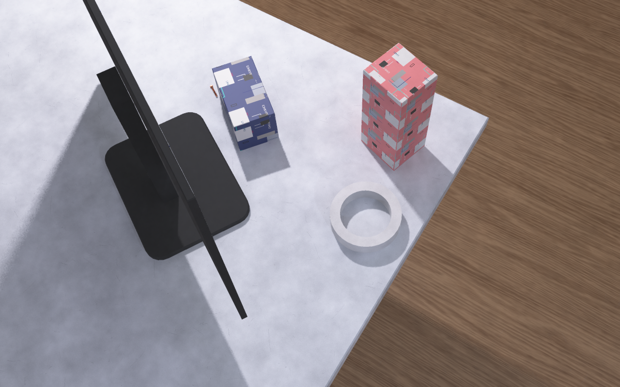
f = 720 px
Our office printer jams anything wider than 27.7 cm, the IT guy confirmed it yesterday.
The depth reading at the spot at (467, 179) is 192 cm.
